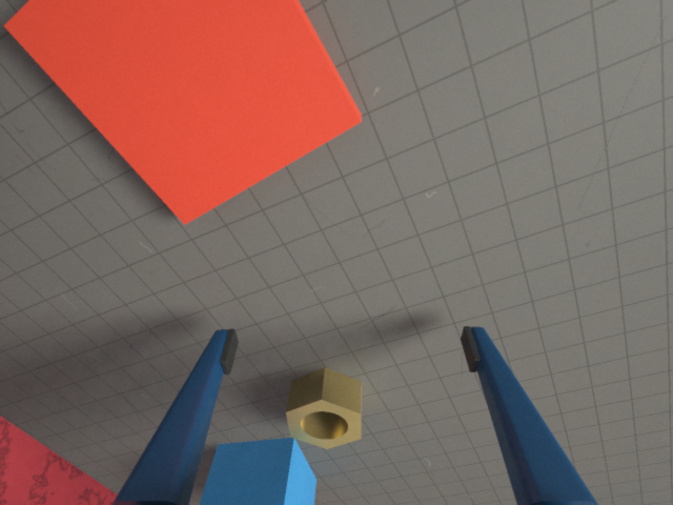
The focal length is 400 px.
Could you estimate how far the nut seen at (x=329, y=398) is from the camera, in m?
0.17
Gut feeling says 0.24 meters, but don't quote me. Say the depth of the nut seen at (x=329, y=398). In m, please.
0.17
